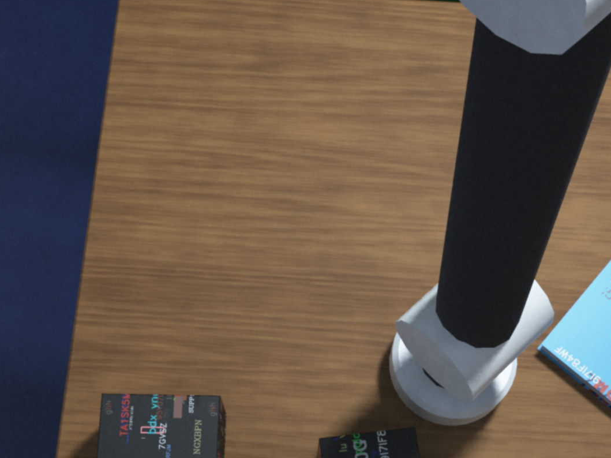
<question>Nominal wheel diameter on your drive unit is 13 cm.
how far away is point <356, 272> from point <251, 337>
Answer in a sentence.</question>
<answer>Between point <251, 337> and point <356, 272>, the distance is 9 cm.</answer>
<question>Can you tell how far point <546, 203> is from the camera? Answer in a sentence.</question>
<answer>The distance between the lens and point <546, 203> is 48 cm.</answer>
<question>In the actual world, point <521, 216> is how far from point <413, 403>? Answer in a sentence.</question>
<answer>The distance from point <521, 216> to point <413, 403> is 31 cm.</answer>
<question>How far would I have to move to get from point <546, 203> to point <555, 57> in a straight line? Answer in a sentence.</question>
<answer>A straight line from point <546, 203> to point <555, 57> would be 12 cm long.</answer>
